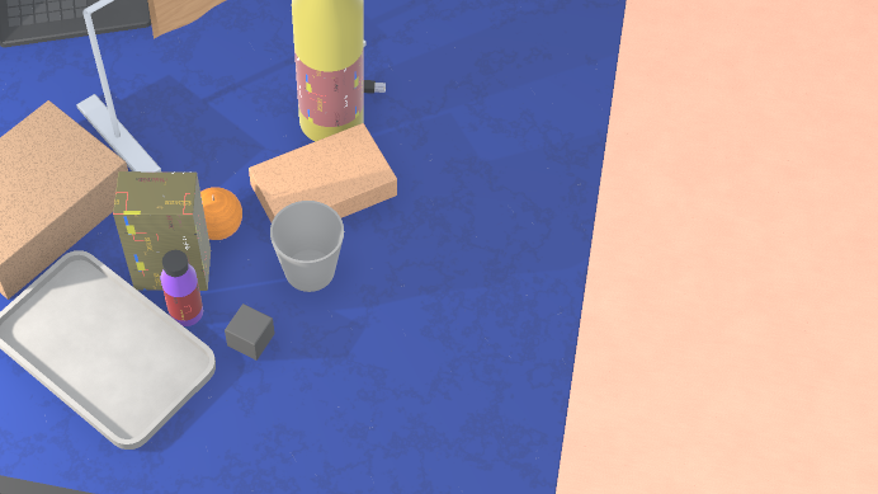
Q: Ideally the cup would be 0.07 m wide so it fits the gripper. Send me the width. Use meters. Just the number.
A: 0.08
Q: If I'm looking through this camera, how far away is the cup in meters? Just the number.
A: 1.79
